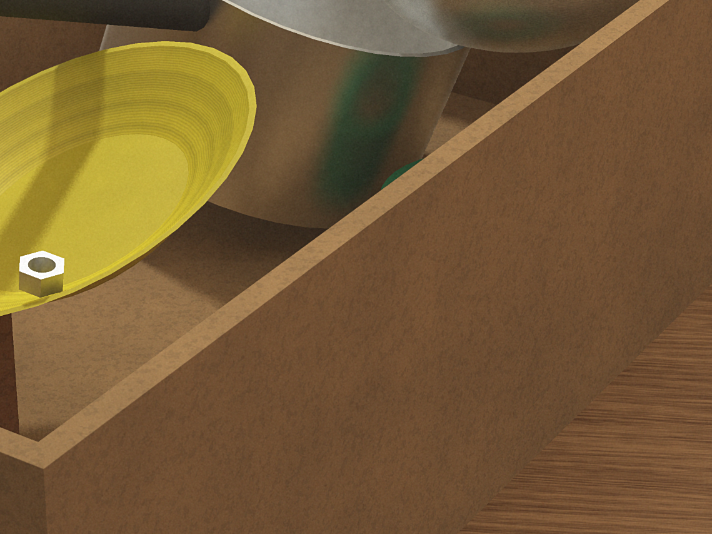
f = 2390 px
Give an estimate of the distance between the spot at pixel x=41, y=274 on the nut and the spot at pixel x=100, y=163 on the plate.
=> 0.106 meters
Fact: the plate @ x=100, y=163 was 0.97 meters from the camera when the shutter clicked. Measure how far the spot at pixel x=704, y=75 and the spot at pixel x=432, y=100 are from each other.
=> 0.143 meters
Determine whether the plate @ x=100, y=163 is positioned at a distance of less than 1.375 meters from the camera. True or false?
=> true
